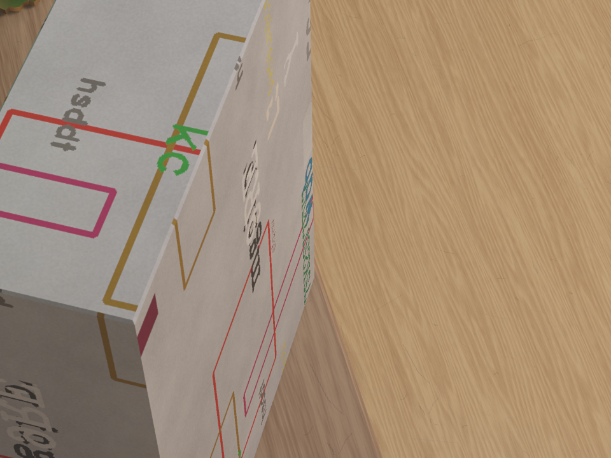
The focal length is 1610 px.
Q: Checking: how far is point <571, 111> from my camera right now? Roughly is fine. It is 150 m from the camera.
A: That 150 m doesn't fit this picture. I'd estimate 149 centimetres.
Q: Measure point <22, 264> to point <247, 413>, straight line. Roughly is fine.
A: 19 centimetres
